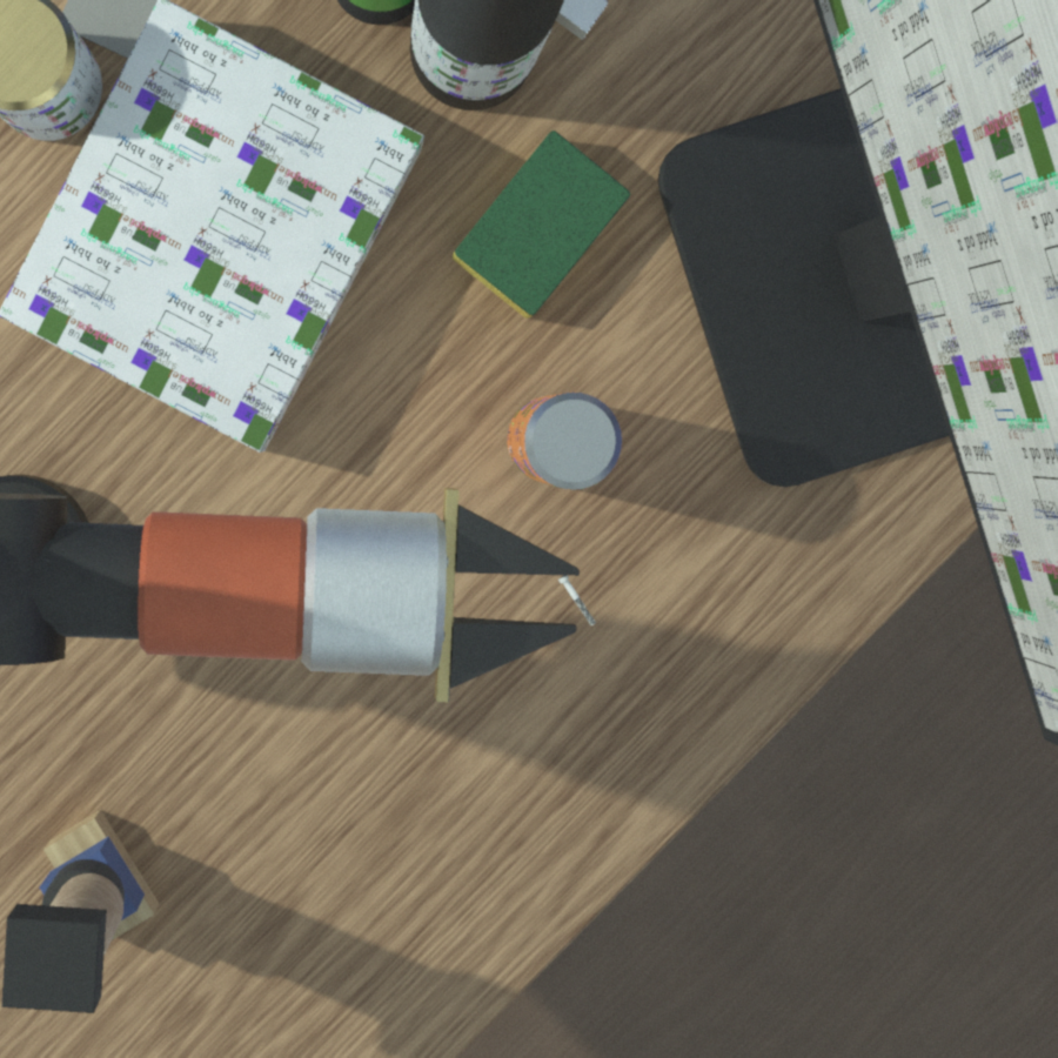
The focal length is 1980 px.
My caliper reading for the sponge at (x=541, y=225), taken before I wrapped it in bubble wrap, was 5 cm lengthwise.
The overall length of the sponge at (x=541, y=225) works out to 5 cm.
